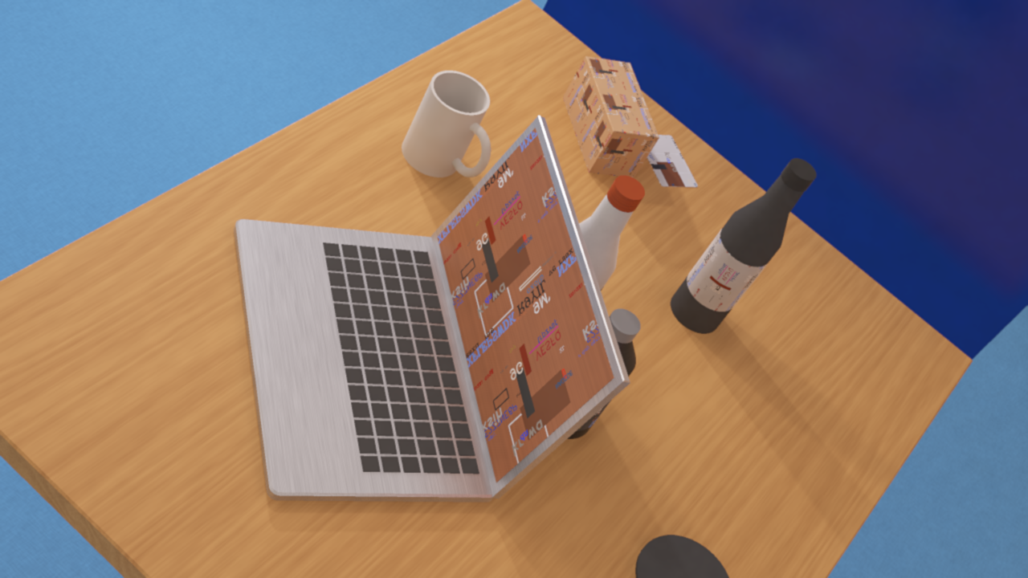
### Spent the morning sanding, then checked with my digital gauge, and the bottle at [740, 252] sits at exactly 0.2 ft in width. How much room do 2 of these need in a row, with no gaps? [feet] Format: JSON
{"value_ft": 0.4}

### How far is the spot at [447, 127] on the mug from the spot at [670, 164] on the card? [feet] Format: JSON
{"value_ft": 1.2}

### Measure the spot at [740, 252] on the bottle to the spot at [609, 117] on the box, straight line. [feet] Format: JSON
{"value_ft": 0.9}

